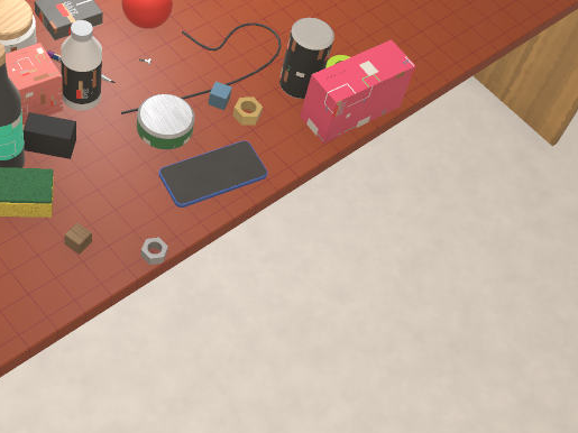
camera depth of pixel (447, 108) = 8 feet
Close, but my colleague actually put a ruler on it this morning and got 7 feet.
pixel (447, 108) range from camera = 7 feet
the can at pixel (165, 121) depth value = 4 feet
